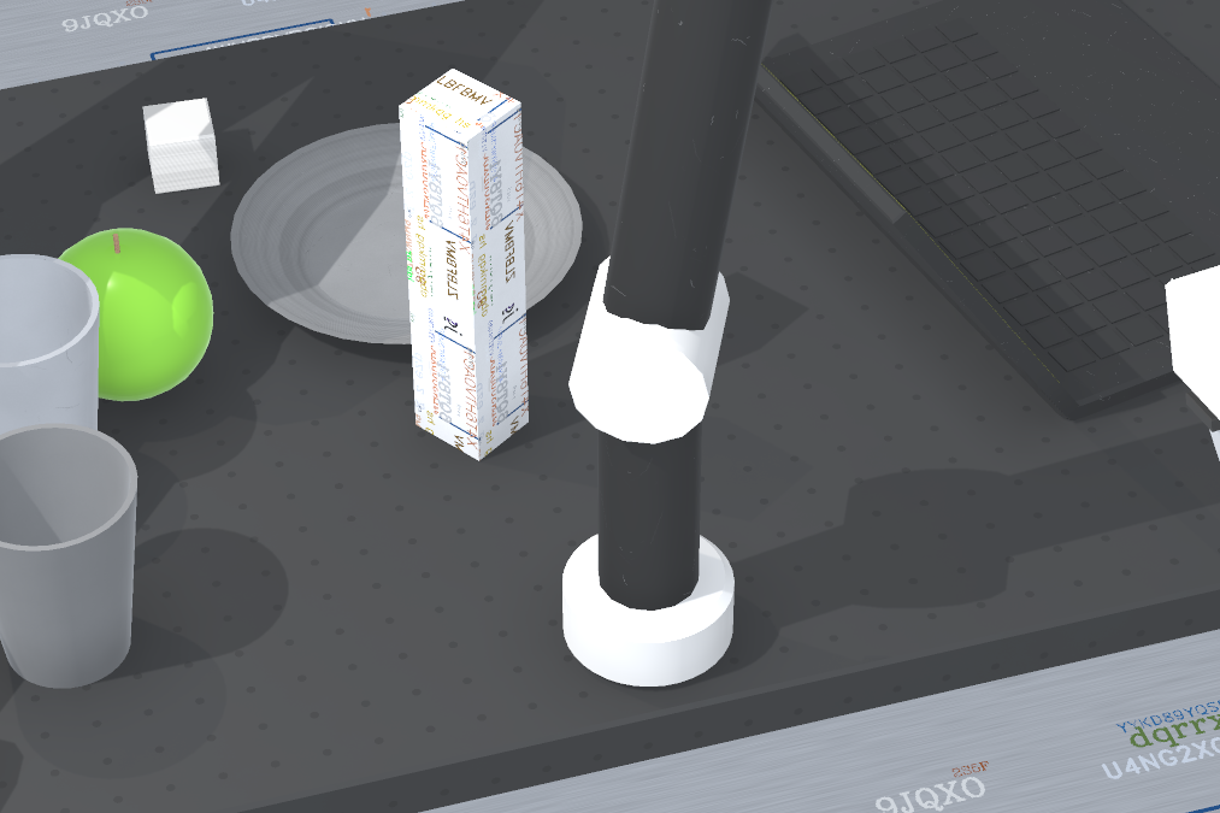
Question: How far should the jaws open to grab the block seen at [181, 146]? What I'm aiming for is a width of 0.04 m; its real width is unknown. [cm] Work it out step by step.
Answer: Distance: about 177.3 cm
Edge pixels: (149, 150), (214, 141)
Size in pixels = sqrt((214 - 149)^2 + (150 - 141)^2) = 66 px
Focal length: about 3500 px
Physical size = distance * size in pixels / focal length = 177.3 * 66 / 3500 = 3.3 cm
